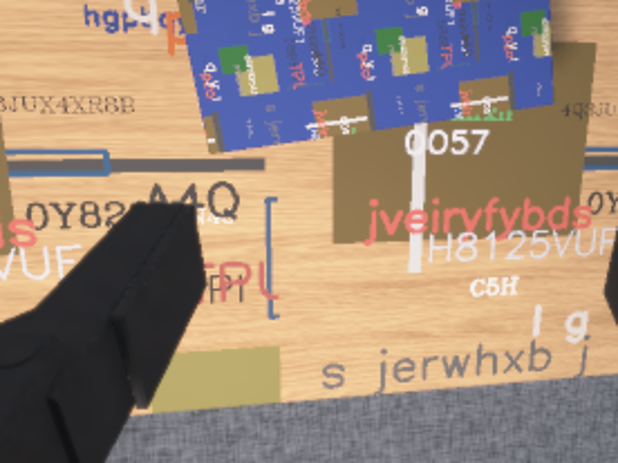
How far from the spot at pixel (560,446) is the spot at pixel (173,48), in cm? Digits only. 163
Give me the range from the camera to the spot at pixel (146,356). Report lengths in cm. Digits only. 8.8
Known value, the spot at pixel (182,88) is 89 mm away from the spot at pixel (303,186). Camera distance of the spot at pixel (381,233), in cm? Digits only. 39
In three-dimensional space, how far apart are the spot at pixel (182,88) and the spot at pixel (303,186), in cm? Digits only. 8.9
